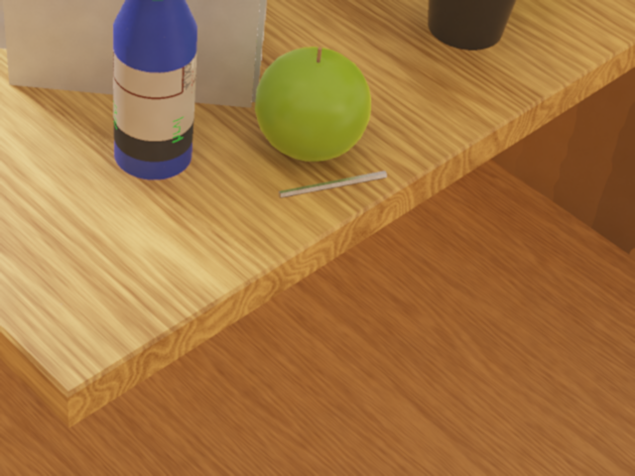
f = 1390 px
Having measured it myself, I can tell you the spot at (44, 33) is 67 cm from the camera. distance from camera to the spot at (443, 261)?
154.3 cm.
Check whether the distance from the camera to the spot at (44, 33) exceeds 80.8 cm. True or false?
False.
